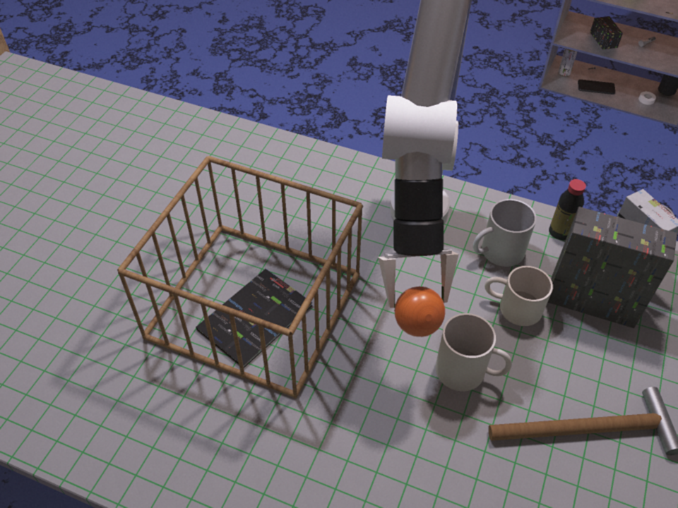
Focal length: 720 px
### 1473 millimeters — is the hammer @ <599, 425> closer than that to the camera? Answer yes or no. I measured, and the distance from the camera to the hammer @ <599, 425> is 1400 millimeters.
Yes.

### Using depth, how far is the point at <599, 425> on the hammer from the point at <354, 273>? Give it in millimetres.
I get 610 millimeters.

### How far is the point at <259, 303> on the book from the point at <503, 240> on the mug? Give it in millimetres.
Straight line: 570 millimeters.

